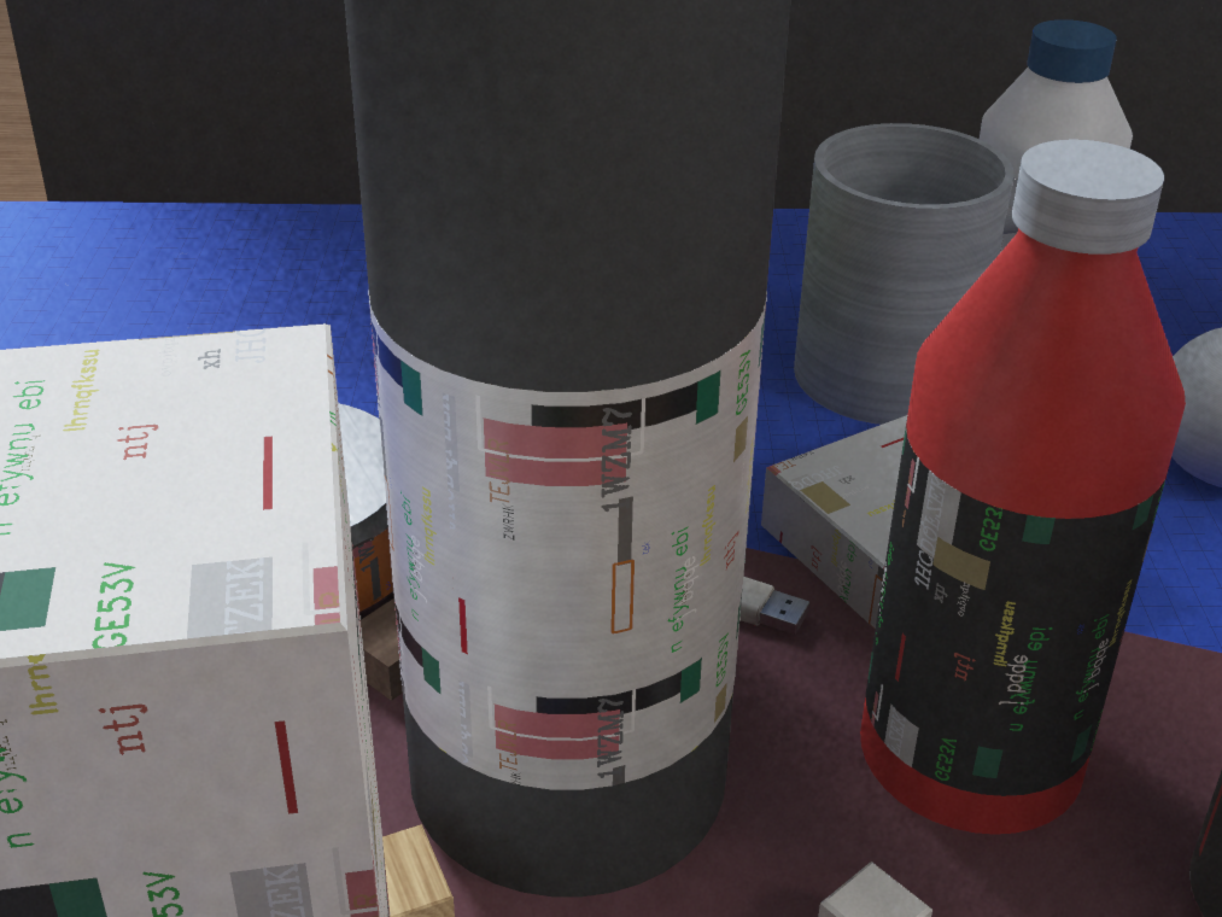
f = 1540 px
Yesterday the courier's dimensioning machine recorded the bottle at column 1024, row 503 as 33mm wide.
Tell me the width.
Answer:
33mm.
